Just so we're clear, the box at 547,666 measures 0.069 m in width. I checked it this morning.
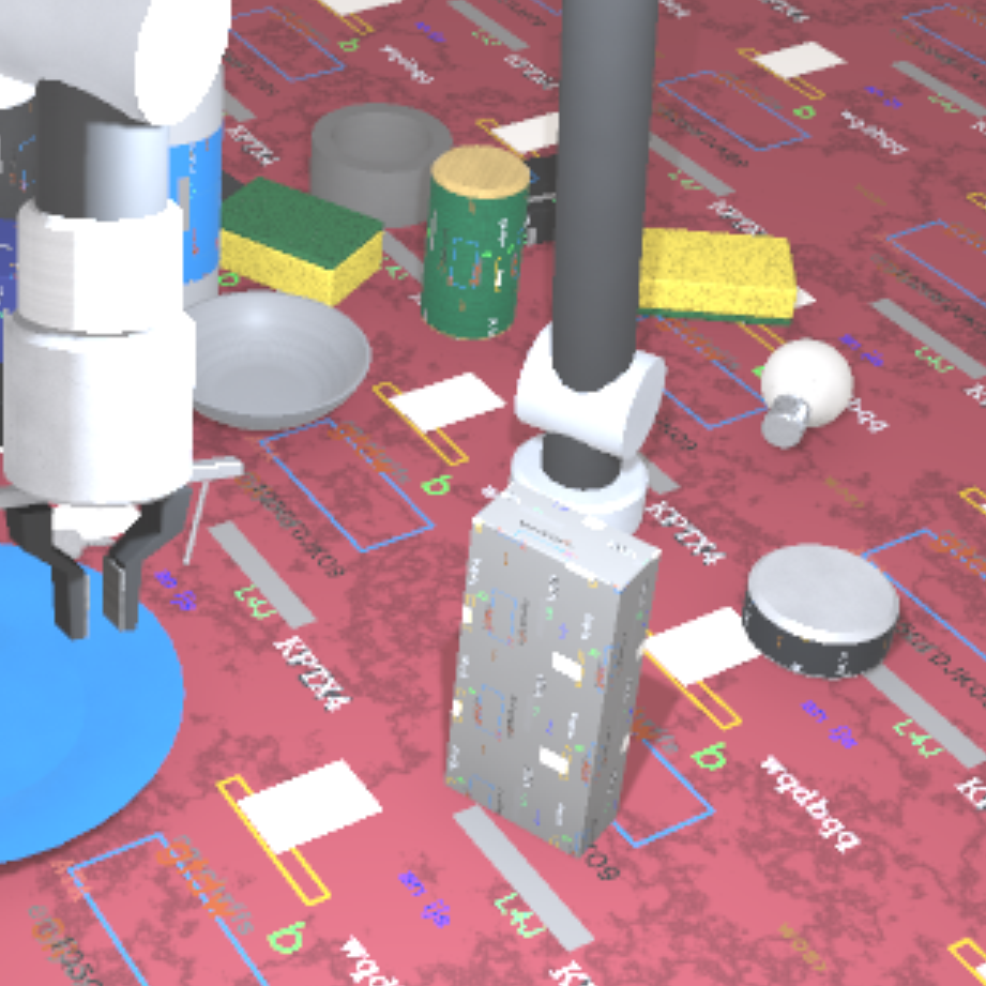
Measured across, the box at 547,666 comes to 0.069 m.
